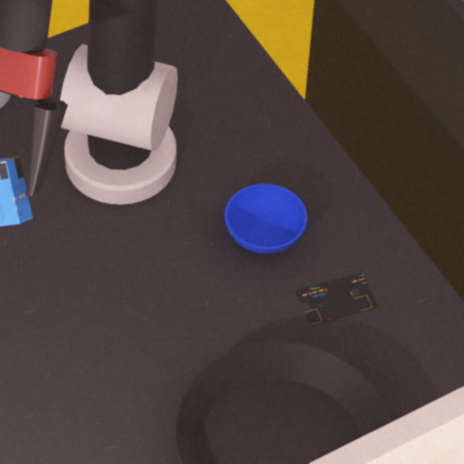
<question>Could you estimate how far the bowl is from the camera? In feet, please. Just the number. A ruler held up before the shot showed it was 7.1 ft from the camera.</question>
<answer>7.1</answer>
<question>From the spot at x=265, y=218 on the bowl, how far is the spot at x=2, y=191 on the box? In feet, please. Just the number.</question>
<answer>1.7</answer>
